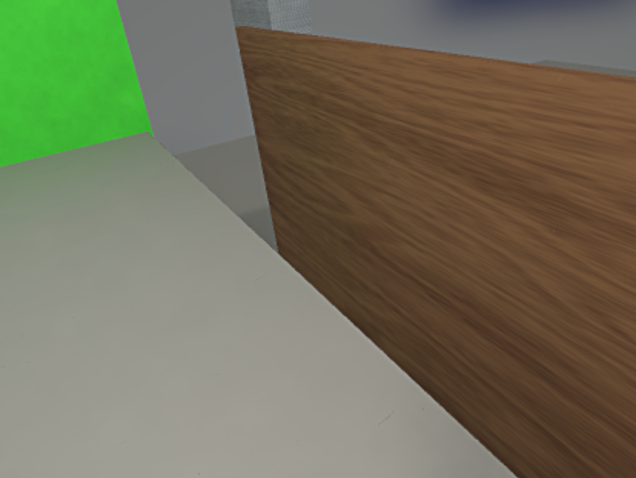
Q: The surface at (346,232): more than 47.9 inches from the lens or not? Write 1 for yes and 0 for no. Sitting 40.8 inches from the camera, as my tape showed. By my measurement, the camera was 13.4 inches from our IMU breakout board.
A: 0
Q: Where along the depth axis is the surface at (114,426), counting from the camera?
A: roughly 16.4 inches
